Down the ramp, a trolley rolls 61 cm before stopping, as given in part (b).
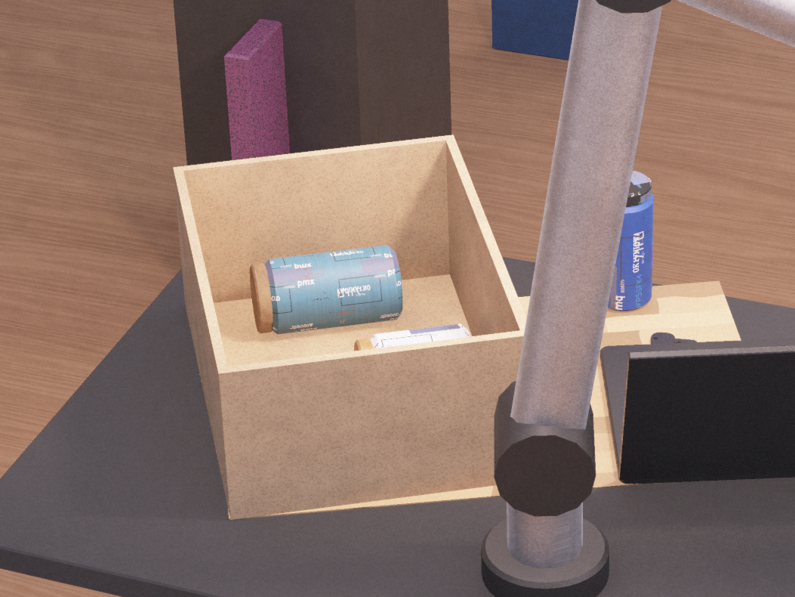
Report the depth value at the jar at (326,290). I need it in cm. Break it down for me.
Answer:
True size ~ 15.7 cm
Opposite edges: (252, 299), (401, 281)
Apparent size = sqrt((401 - 252)**2 + (299 - 281)**2) = 150 px
Focal length ~ 2870 px
Depth = focal length * true size / apparent size = 2870 * 15.7 / 150 = 300.4 cm
